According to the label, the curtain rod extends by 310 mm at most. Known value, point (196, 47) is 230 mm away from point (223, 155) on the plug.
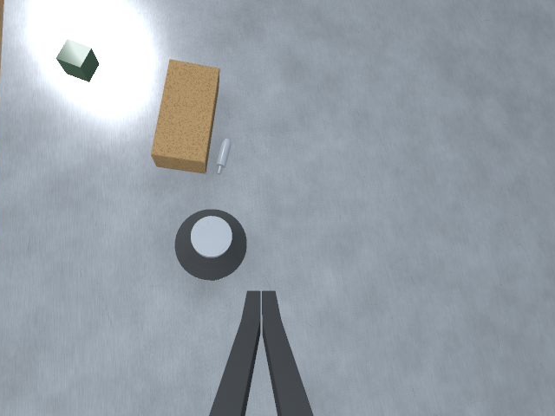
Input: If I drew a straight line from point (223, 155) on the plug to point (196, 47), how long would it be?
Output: 230 mm.
